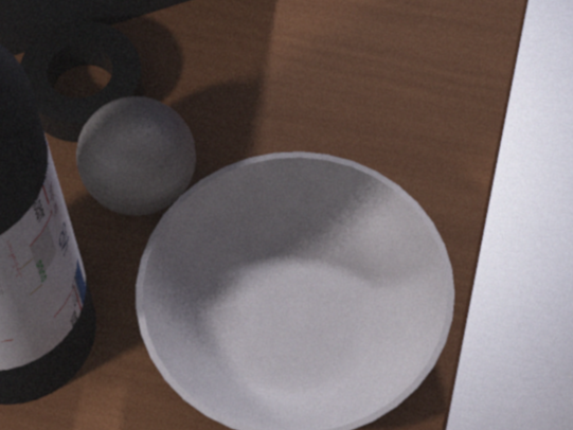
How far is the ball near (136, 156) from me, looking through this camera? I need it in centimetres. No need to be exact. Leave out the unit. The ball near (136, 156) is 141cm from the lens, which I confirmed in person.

141

